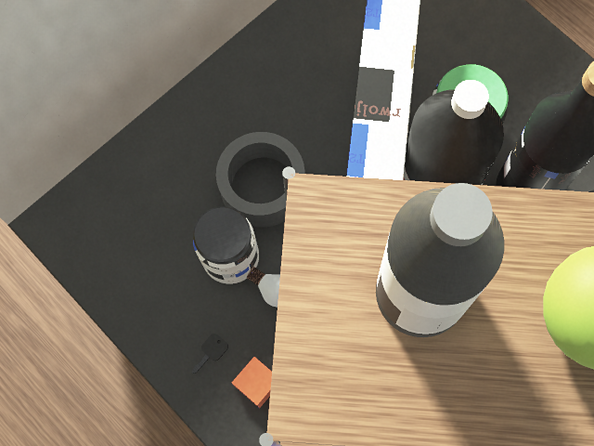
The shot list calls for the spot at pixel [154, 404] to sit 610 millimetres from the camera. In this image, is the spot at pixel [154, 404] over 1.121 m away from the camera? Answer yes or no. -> yes
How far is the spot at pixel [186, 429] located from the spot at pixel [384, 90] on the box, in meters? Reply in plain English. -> Measured in 3D, the distance from the spot at pixel [384, 90] on the box to the spot at pixel [186, 429] is 1.108 m.
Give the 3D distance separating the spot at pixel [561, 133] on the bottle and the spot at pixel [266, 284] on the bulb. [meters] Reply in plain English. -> The Euclidean distance from the spot at pixel [561, 133] on the bottle to the spot at pixel [266, 284] on the bulb measures 0.365 m.
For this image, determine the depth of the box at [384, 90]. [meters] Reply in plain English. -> The box at [384, 90] has a depth from the camera of 0.865 m.
